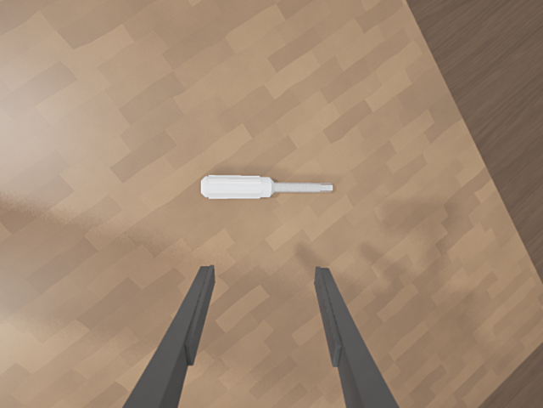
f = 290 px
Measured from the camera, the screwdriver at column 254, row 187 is 0.194 m away.
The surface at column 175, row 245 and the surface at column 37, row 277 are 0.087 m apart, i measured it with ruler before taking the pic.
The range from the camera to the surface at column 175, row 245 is 0.204 m.
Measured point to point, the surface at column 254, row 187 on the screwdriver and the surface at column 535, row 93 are 1.464 m apart.
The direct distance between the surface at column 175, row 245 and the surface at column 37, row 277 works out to 0.087 m.
